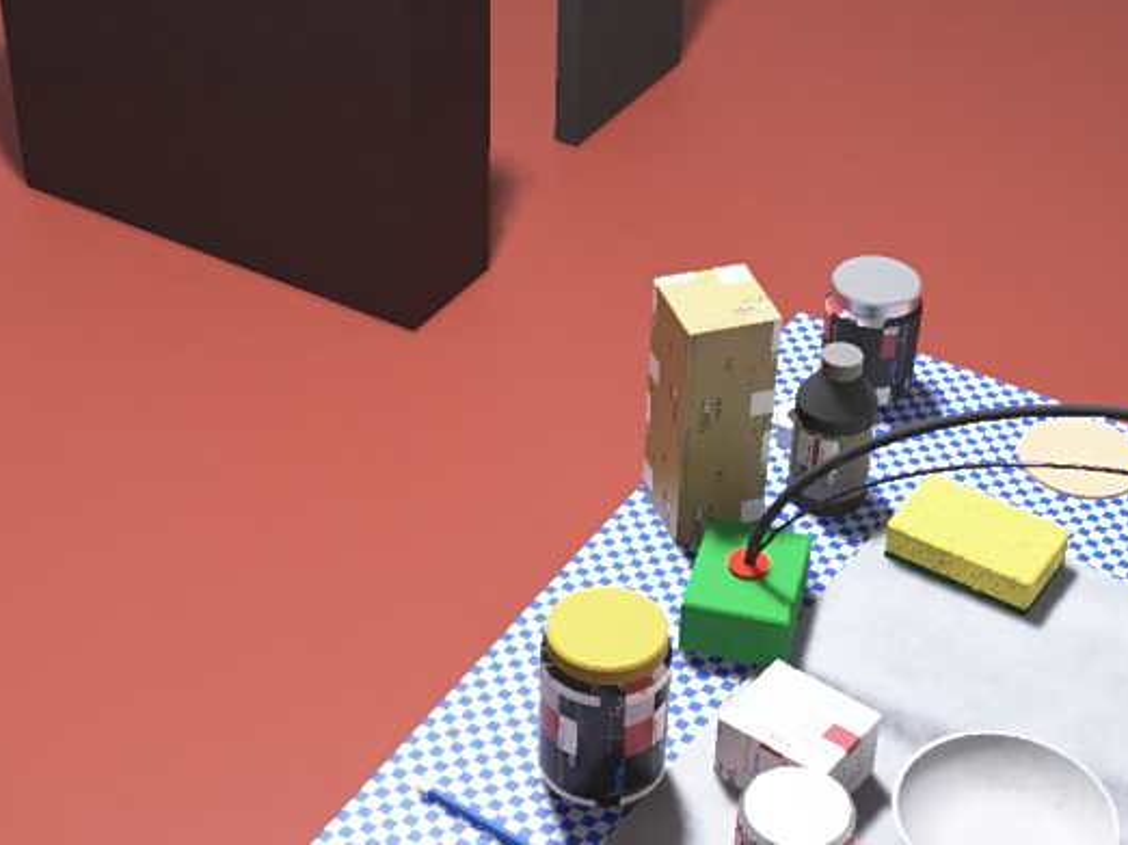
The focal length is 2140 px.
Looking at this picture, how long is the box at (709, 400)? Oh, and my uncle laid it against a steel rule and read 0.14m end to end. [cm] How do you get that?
Actual size ≈ 14.0 cm (given)
There's nothing to calculate: the length is 14.0 cm.
